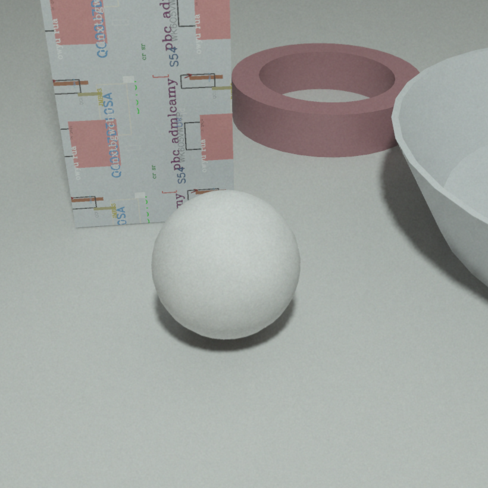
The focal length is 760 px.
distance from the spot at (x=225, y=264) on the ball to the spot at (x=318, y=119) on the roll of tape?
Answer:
159mm
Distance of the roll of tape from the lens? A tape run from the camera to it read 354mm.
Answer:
354mm
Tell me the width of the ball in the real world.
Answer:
46mm
